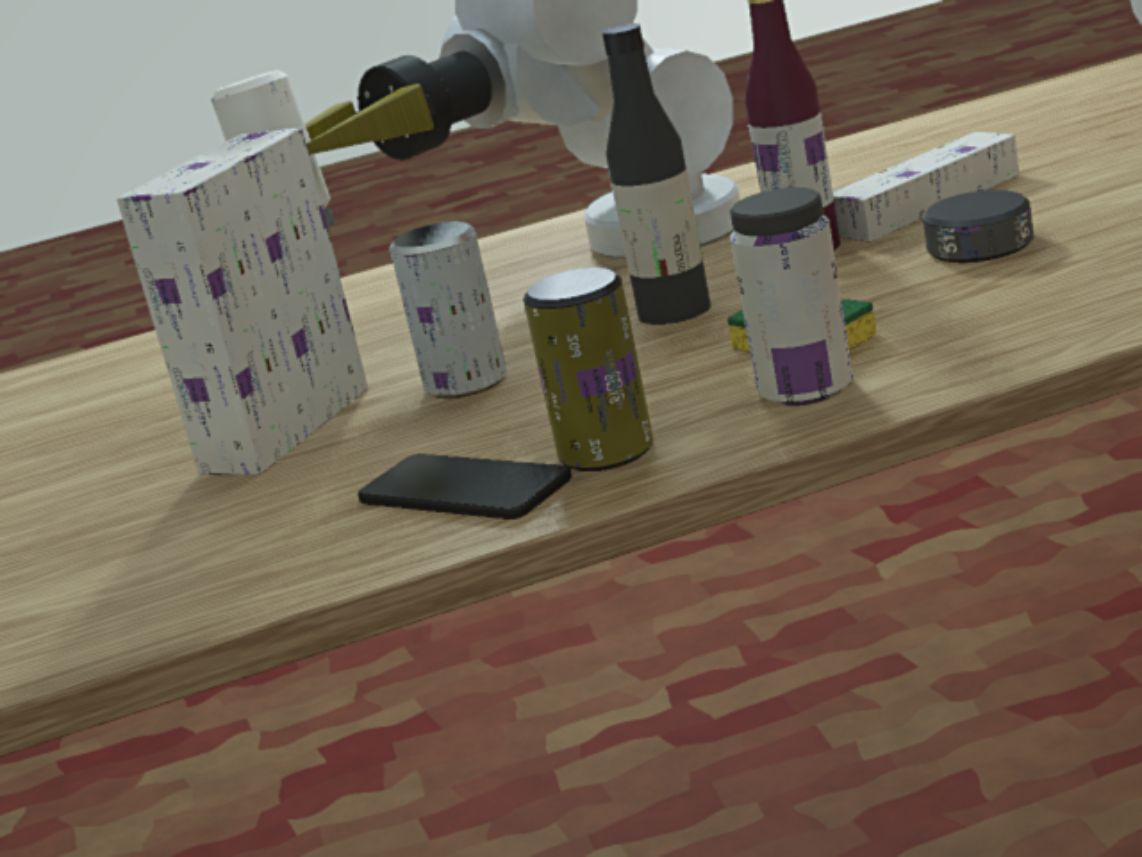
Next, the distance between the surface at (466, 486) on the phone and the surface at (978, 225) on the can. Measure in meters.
0.49 meters.

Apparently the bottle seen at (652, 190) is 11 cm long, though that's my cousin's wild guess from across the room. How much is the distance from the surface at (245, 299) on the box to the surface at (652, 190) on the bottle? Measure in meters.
0.33 meters.

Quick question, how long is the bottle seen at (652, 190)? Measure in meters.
0.23 meters.

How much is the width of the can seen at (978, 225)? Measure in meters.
0.08 meters.

